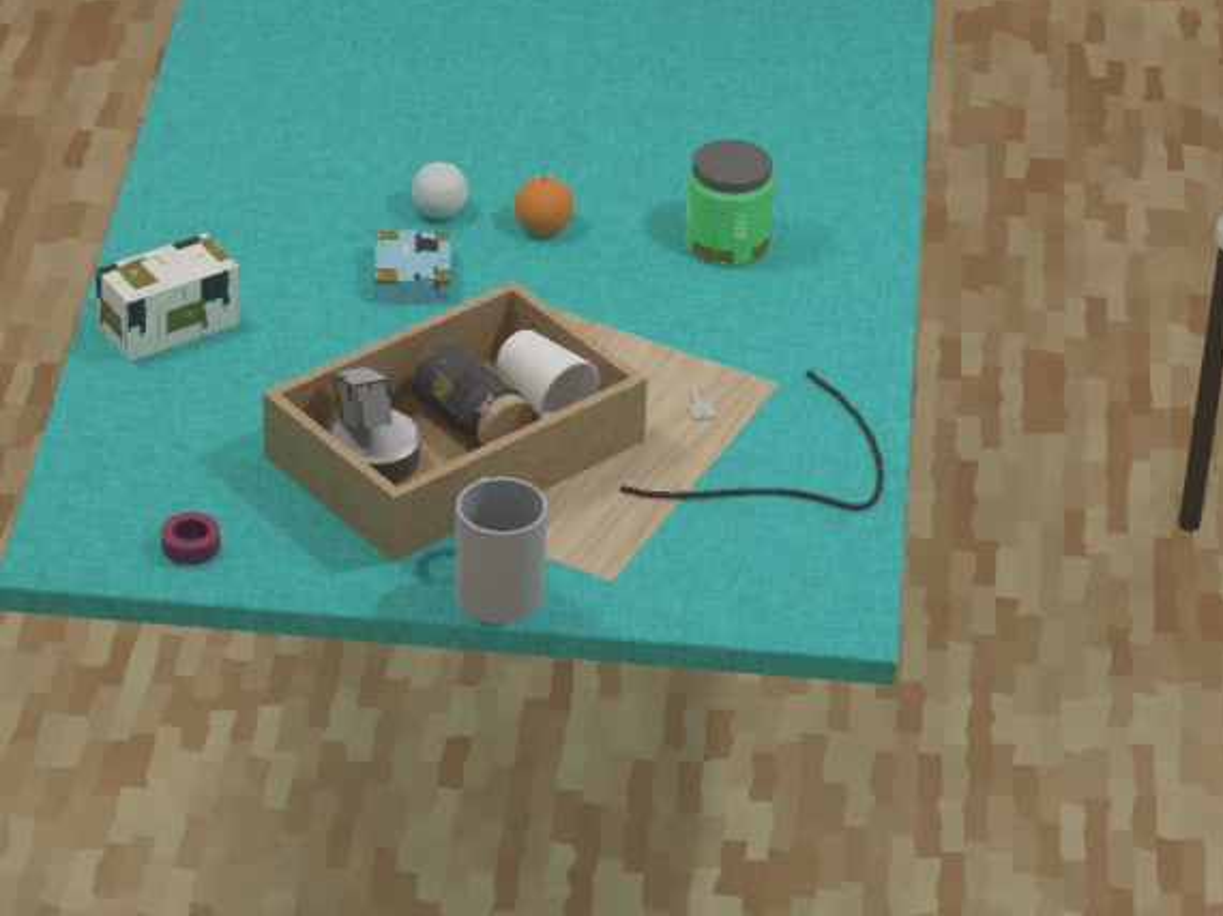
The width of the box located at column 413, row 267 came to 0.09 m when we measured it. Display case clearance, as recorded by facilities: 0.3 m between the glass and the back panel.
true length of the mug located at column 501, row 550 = 0.16 m
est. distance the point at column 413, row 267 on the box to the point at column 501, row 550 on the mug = 0.66 m
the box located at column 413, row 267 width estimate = 0.09 m
